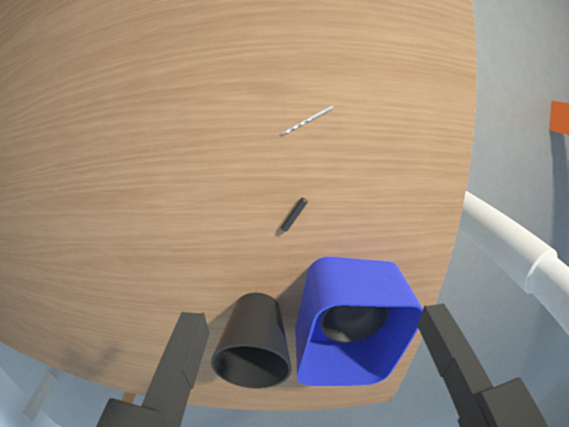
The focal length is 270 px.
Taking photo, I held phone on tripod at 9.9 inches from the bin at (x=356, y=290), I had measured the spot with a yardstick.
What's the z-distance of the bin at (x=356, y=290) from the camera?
9.9 inches.

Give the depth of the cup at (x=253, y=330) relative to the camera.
Roughly 10.1 inches.

